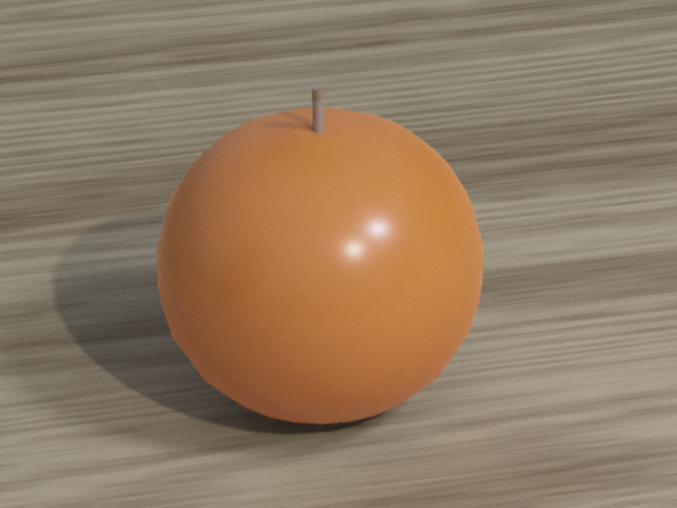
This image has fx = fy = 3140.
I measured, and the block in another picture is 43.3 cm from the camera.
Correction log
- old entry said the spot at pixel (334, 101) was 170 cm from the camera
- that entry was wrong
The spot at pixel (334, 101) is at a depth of 82.3 cm.
